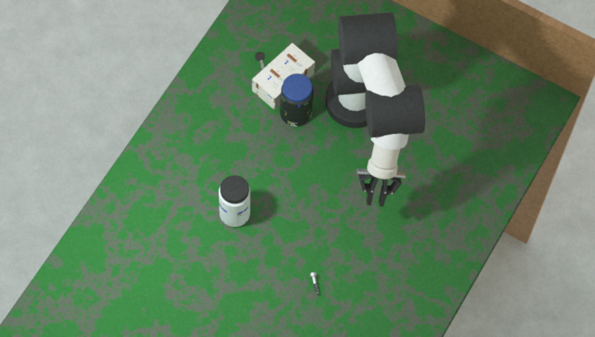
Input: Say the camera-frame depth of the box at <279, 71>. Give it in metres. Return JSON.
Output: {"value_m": 3.72}
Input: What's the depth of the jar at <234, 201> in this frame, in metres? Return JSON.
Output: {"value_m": 3.49}
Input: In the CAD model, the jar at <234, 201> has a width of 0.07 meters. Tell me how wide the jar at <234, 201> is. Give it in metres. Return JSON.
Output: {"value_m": 0.07}
